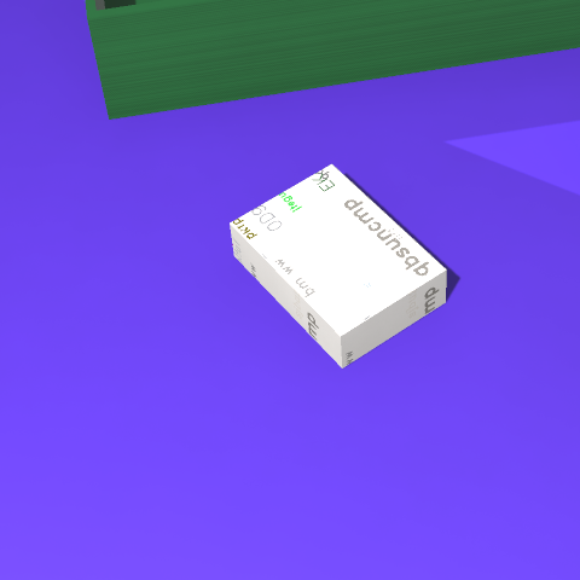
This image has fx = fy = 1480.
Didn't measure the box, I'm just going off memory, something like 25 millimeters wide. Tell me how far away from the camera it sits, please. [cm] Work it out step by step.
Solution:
Actual size ~ 9.7 cm
Endpoints: (275, 195), (403, 328)
Size in pixels = sqrt((403 - 275)**2 + (328 - 195)**2) = 185 px
Distance = focal length * actual size / size in pixels = 1480 * 9.7 / 185 = 77.6 cm
